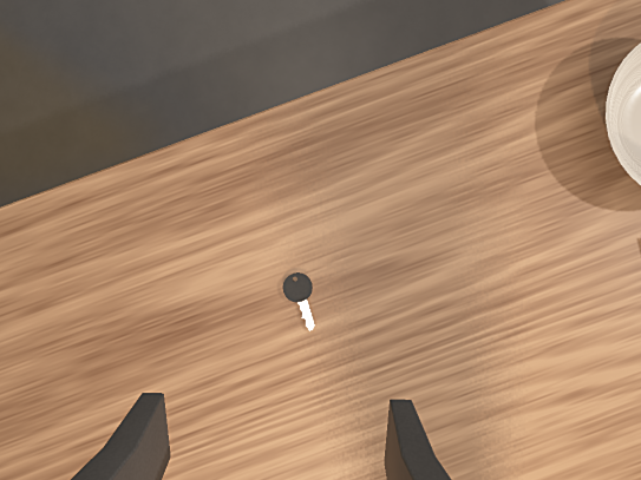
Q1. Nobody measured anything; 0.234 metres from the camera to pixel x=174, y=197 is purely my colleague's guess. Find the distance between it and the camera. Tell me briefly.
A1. About 0.384 metres.

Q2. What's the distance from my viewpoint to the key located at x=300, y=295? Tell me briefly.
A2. Roughly 0.381 metres from the viewpoint.

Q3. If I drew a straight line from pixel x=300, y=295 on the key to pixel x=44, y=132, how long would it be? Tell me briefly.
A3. About 0.964 metres, straight-line.

